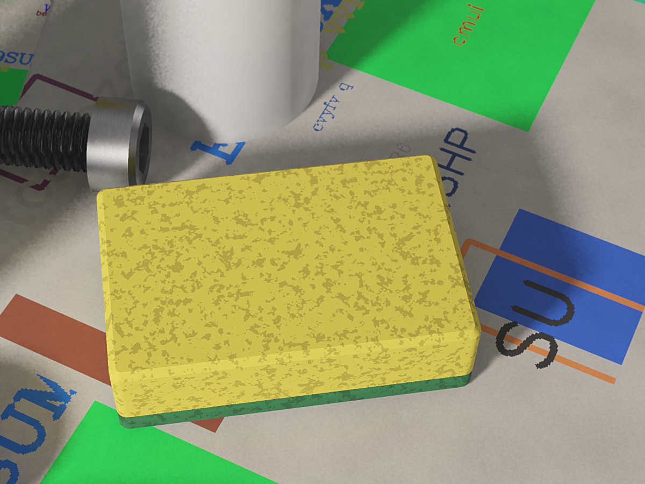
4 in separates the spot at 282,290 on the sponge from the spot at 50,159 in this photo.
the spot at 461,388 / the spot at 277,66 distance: 5 in
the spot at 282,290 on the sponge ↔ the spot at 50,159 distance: 4 in
